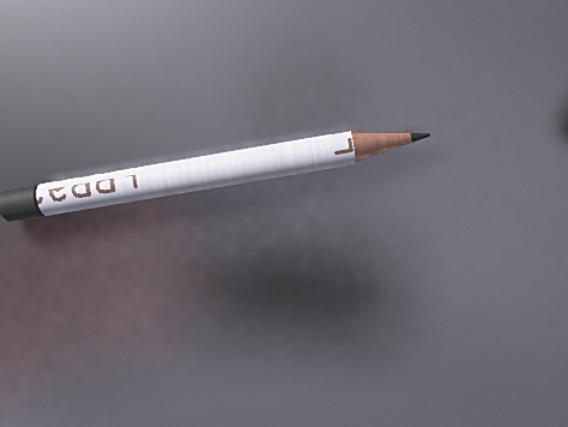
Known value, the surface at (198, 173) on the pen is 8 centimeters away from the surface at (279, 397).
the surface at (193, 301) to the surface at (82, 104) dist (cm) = 7
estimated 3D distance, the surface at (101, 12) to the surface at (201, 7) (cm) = 3
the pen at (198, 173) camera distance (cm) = 19
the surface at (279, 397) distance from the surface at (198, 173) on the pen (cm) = 8
